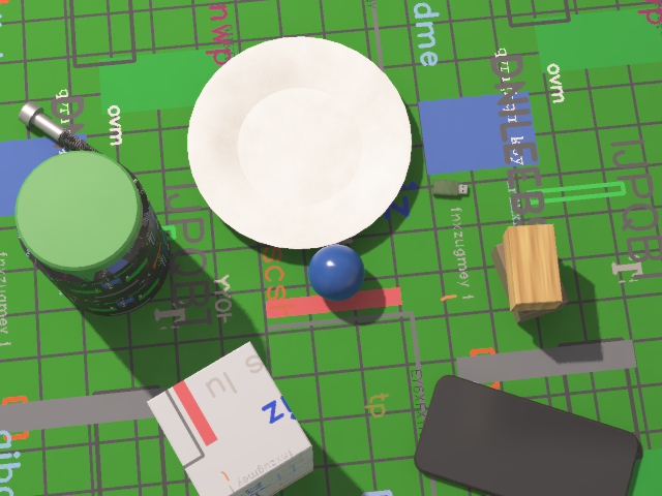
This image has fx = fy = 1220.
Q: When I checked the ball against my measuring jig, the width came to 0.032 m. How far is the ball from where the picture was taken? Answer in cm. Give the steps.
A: Actual size ≈ 3.2 cm (your figure)
Edge pixels: (308, 272), (364, 272)
Apparent size = 364 − 308 = 56 px
Depth = focal length × actual size / apparent size = 1220 × 3.2 / 56 = 69.7 cm
